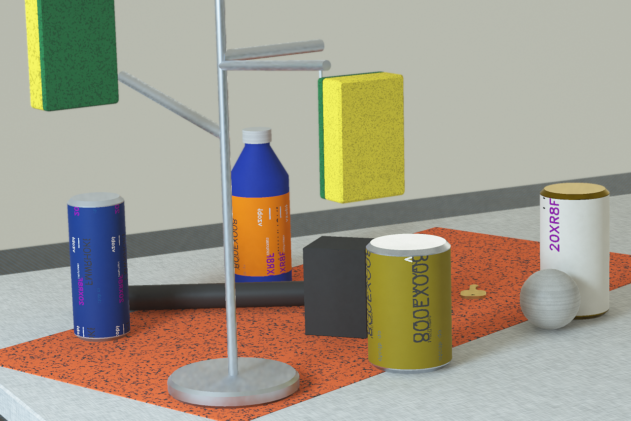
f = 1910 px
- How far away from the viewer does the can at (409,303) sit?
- It's about 1.64 m away.
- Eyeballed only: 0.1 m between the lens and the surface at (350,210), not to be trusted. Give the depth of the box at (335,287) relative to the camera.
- The box at (335,287) sits about 1.78 m away.
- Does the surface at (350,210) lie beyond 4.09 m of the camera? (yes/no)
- yes
